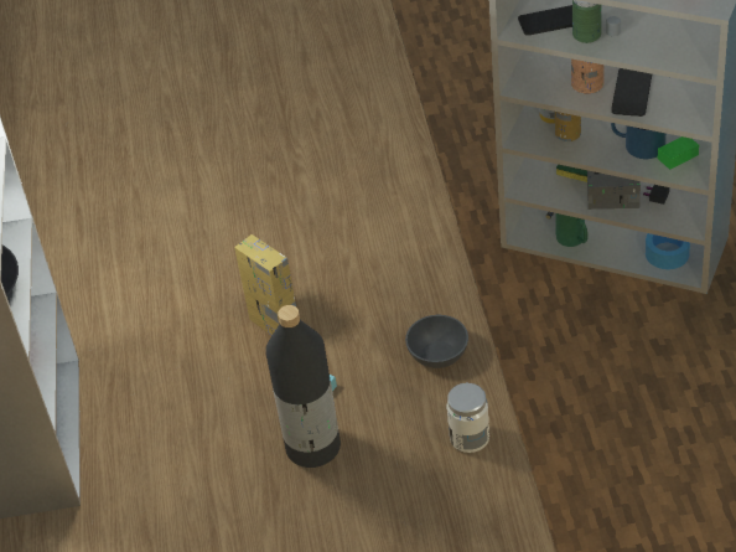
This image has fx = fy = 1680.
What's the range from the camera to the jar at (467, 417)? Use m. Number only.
2.55
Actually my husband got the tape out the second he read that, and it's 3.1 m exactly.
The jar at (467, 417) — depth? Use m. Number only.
3.1
